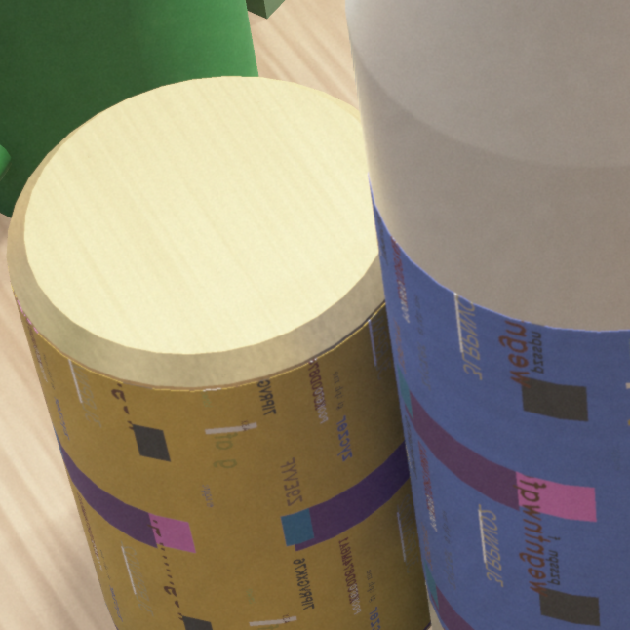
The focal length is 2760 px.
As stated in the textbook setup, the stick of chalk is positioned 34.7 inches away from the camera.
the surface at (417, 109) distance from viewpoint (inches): 15.4
